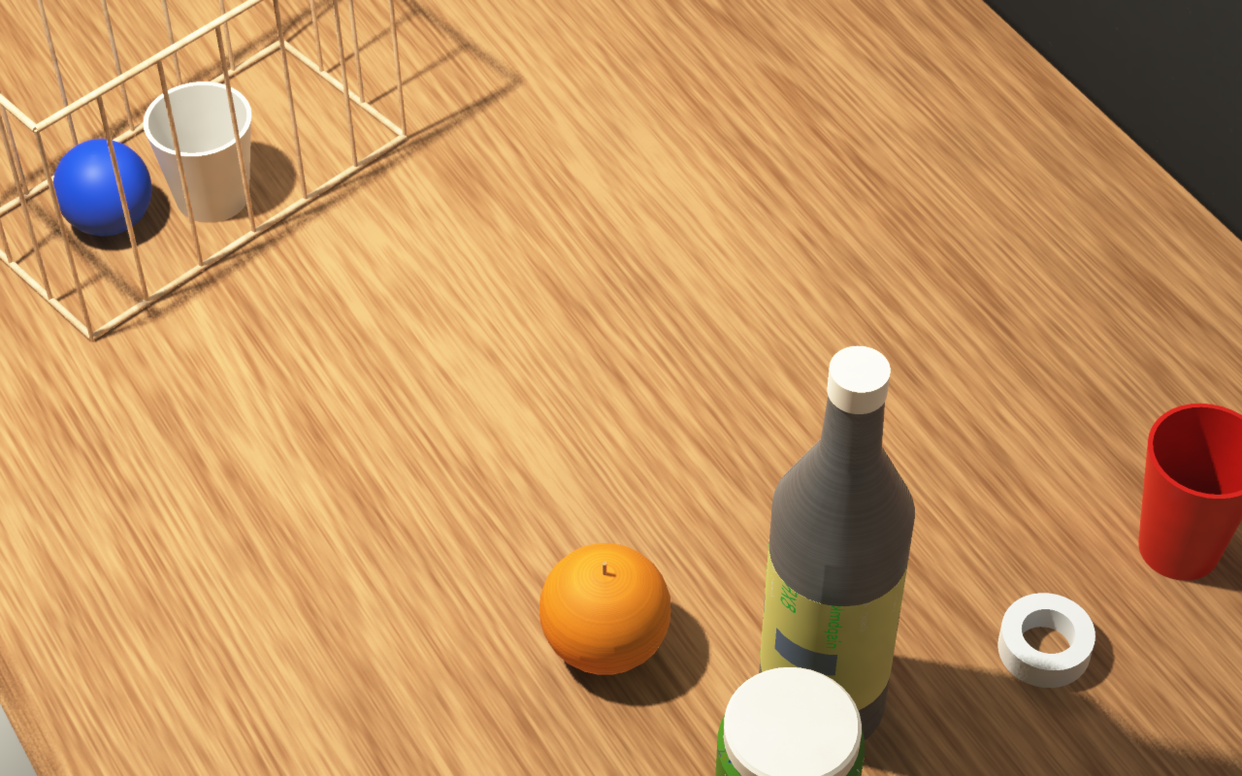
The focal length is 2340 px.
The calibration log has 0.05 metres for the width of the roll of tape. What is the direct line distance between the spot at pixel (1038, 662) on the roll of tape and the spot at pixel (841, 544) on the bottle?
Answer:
0.21 metres
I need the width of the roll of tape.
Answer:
0.05 metres
